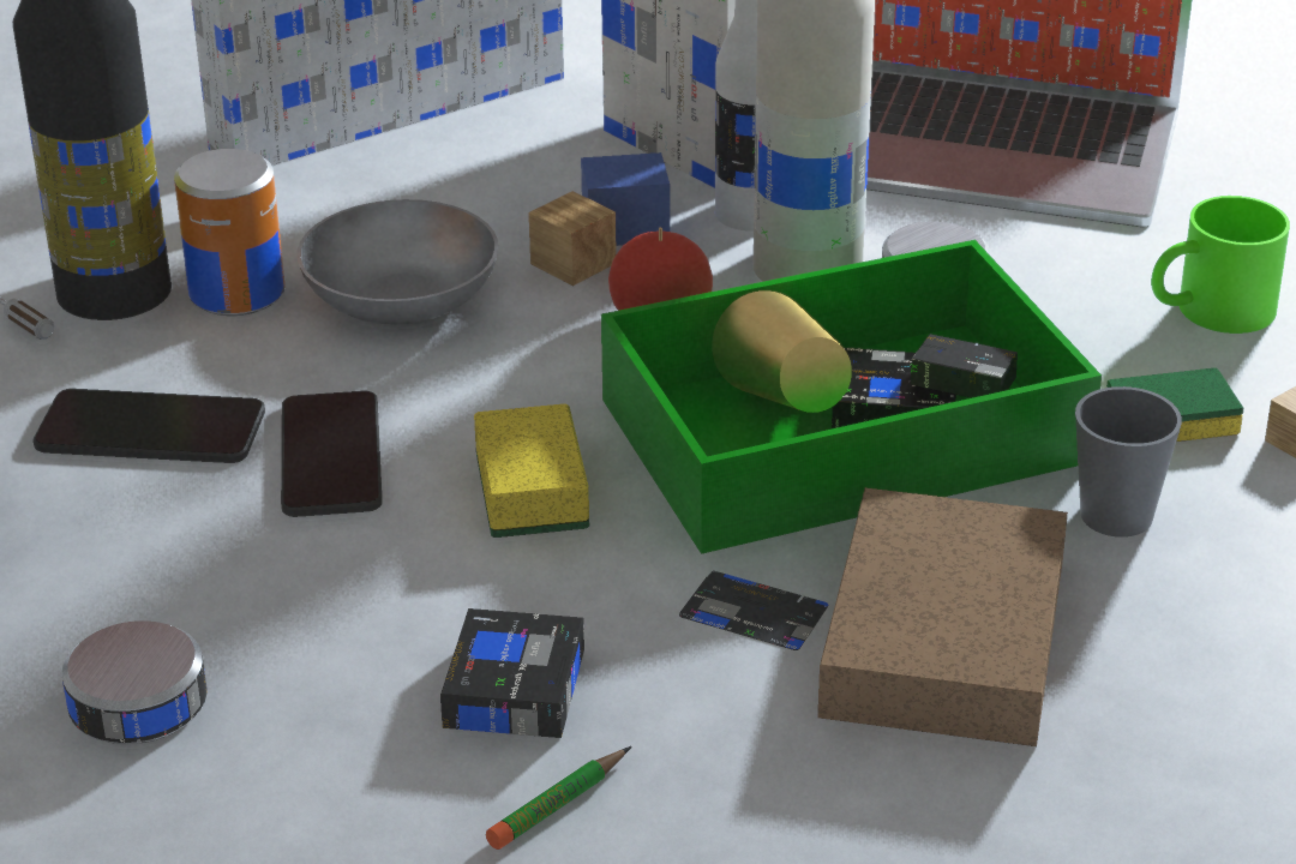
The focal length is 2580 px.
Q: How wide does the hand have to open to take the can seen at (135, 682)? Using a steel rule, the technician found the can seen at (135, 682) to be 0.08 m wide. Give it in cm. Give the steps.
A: Actual size: about 8.0 cm (given)
Answer: 8.0 cm
